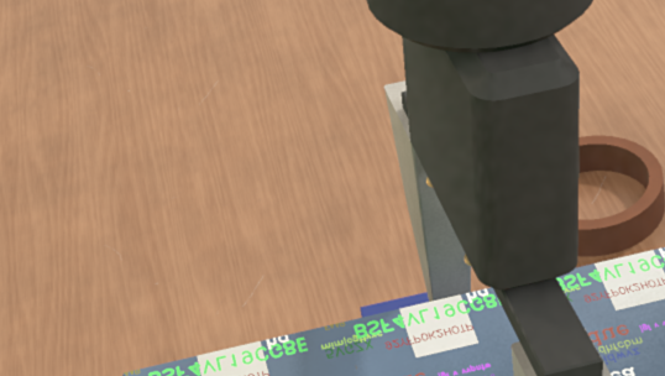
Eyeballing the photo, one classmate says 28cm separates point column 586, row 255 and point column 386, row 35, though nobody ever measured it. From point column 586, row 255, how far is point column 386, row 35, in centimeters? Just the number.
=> 31.7
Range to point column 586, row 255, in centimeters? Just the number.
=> 92.1
